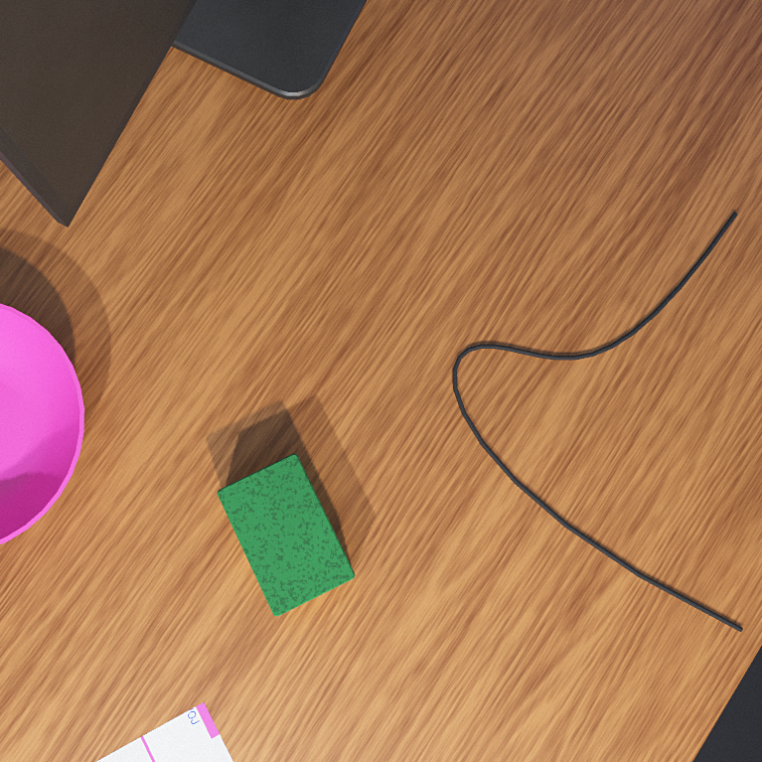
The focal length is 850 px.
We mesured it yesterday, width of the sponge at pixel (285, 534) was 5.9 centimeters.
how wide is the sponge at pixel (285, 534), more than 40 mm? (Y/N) Y
